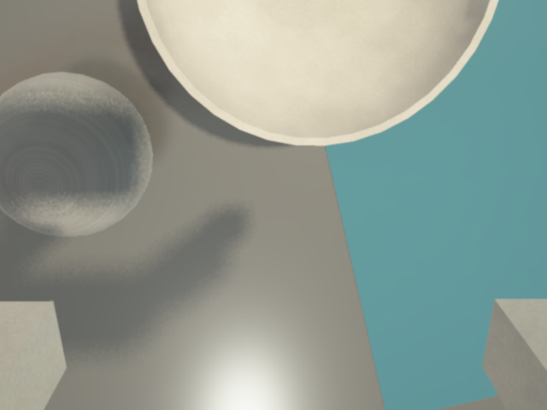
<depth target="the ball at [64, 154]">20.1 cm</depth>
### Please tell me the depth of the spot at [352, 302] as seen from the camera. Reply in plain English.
The distance between the lens and the spot at [352, 302] is 32.2 cm.

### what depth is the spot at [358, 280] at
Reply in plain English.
Seen from the camera, the spot at [358, 280] lies at a depth of 31.6 cm.

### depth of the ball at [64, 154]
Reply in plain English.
The ball at [64, 154] is at a depth of 20.1 cm.

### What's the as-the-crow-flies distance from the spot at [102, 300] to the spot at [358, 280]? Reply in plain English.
A straight line from the spot at [102, 300] to the spot at [358, 280] would be 15.8 cm long.

